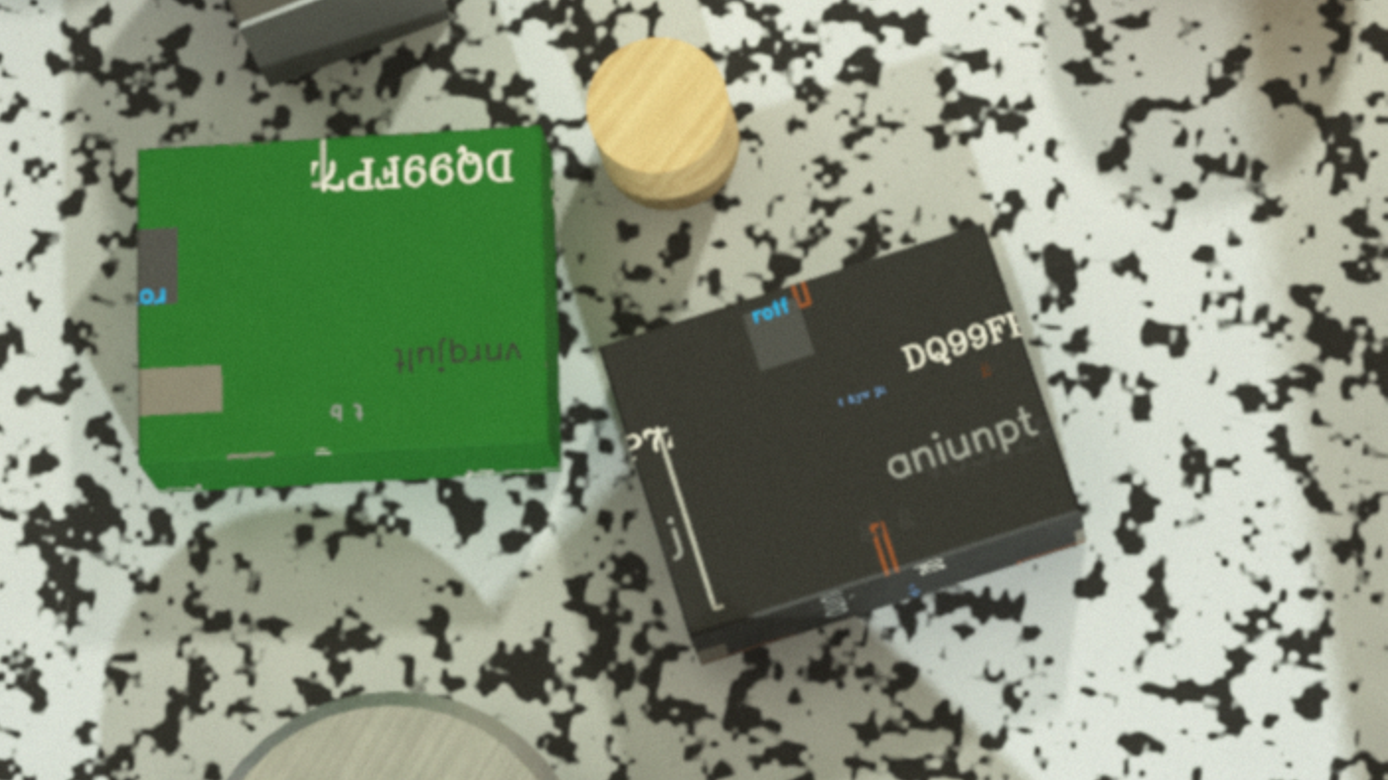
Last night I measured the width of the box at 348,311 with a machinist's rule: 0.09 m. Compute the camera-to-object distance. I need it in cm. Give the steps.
Real span = 9.0 cm, as given
Endpoints: (139, 320), (555, 298)
Apparent span = √((555 − 139)² + (320 − 298)²) = 417 px
Focal length ≈ 6090 px
Distance from the camera = focal length × real span ÷ apparent span = 6090 × 9.0 ÷ 417 = 131.4 cm
